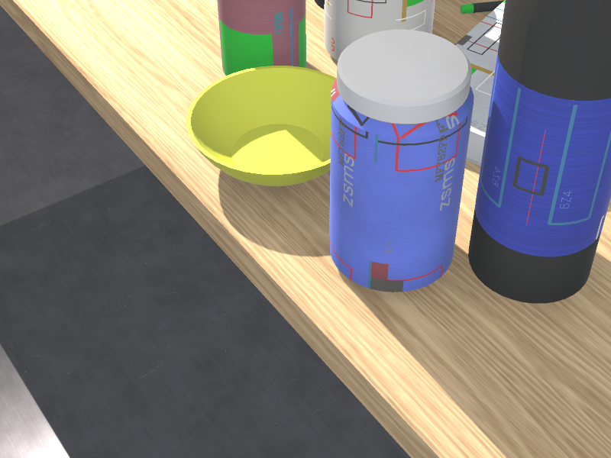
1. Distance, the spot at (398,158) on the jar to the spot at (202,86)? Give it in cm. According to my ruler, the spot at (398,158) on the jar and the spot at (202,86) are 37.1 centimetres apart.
37.1 centimetres
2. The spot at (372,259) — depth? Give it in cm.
75.9 centimetres
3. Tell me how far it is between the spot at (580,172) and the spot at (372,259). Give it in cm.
17.1 centimetres
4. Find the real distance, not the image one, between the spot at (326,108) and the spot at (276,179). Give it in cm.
13 centimetres
